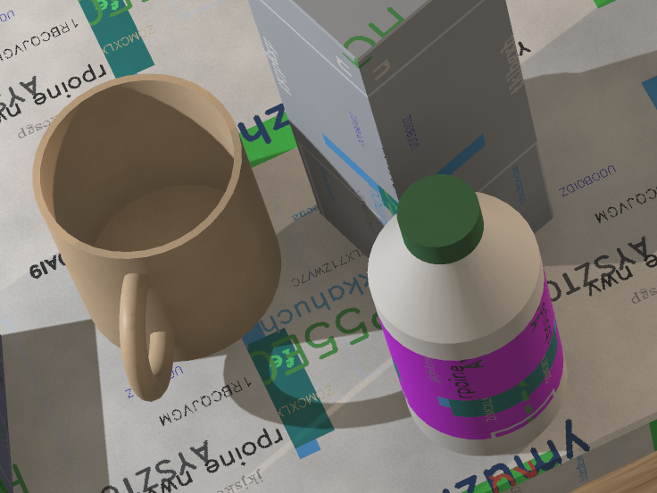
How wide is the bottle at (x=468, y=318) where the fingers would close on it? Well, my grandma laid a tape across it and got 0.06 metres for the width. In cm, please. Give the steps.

Real size ≈ 6.0 cm (your figure)
There's nothing to calculate: the width is 6.0 cm.
